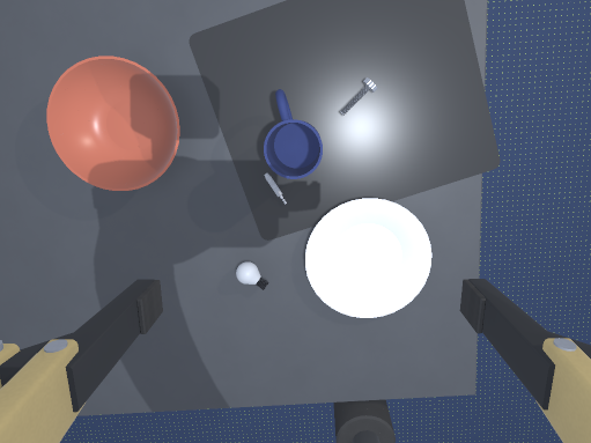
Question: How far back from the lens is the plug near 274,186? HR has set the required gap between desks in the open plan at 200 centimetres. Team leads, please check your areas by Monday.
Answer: about 50.2 centimetres

